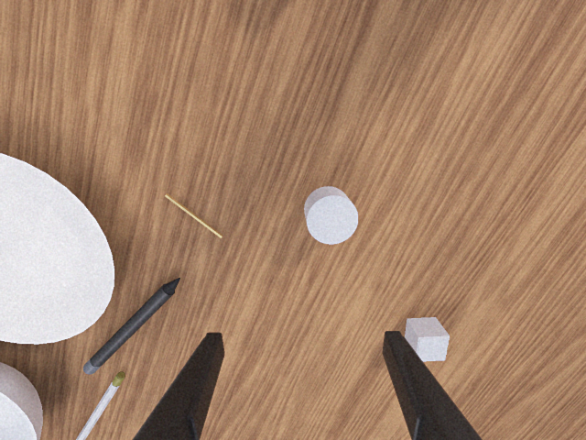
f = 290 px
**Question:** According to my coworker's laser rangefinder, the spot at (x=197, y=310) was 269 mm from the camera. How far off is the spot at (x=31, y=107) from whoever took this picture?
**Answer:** roughly 207 mm

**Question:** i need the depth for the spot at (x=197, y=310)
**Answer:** 269 mm

